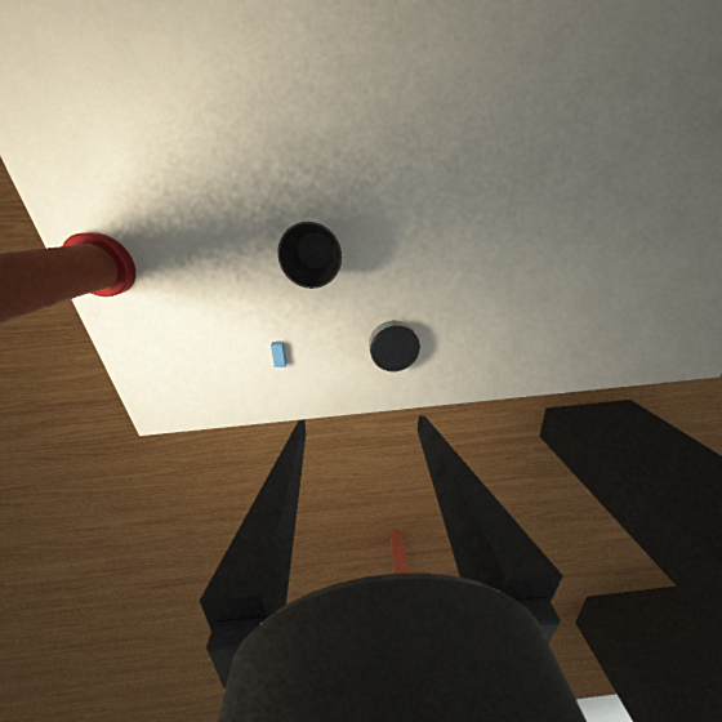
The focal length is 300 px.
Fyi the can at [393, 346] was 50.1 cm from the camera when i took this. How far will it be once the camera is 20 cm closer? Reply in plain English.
That comes to 30.1 cm.
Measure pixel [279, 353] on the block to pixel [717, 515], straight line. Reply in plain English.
Taking depth into account, pixel [279, 353] on the block and pixel [717, 515] are 135.9 cm apart.
